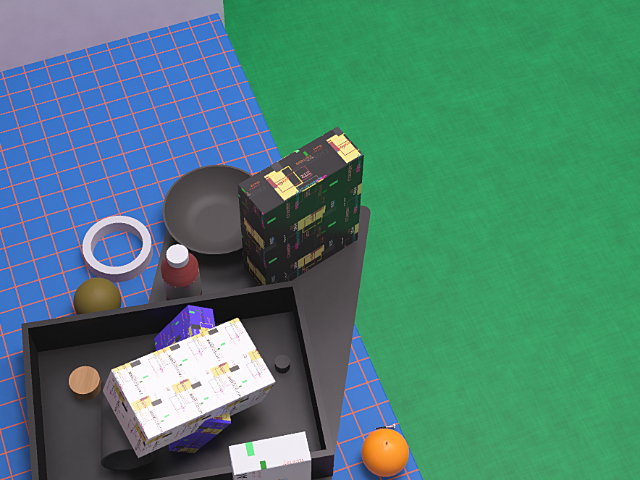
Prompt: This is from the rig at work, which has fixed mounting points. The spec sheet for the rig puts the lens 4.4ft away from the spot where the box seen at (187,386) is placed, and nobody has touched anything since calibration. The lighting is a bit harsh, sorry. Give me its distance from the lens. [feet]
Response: 4.4

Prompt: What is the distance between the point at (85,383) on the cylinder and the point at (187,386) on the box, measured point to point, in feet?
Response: 0.6

